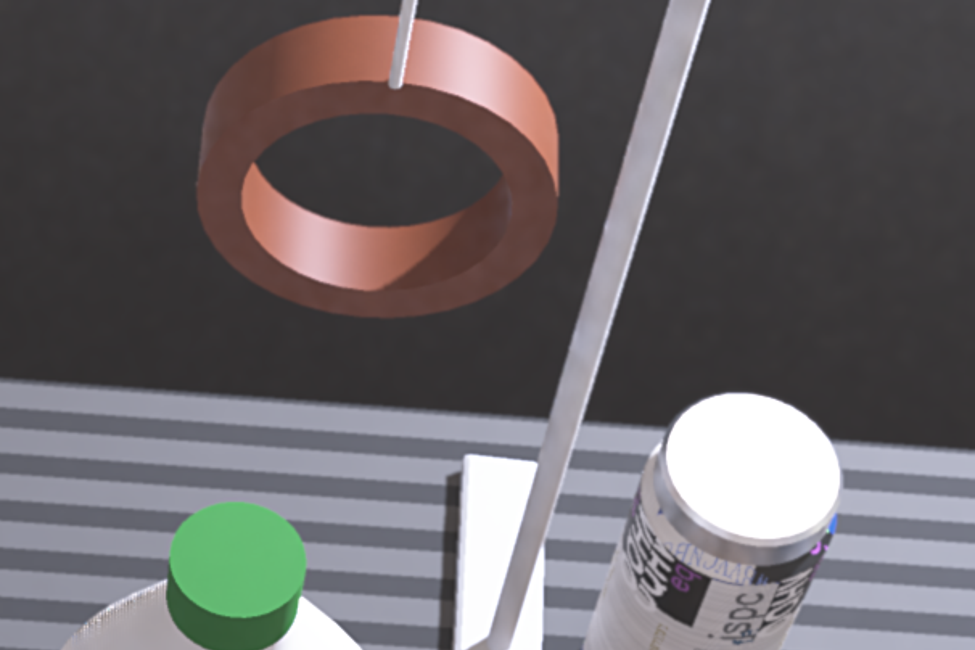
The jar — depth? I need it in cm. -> 80.7 cm
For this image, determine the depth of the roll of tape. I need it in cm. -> 69.7 cm
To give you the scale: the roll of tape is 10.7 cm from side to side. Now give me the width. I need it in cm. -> 10.7 cm
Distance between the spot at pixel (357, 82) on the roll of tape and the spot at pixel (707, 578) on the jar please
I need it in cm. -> 22.7 cm
